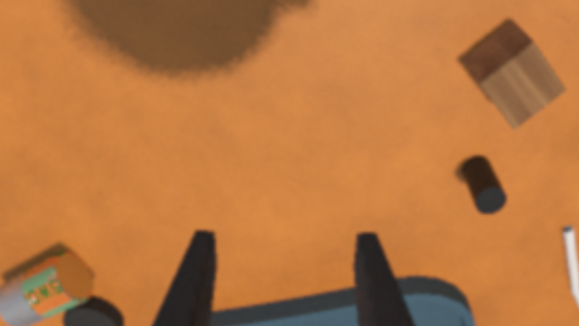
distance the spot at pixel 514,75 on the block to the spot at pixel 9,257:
32cm
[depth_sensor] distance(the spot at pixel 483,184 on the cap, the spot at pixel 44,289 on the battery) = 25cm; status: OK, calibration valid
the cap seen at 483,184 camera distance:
28.4cm
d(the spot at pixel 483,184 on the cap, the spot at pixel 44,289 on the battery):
25cm
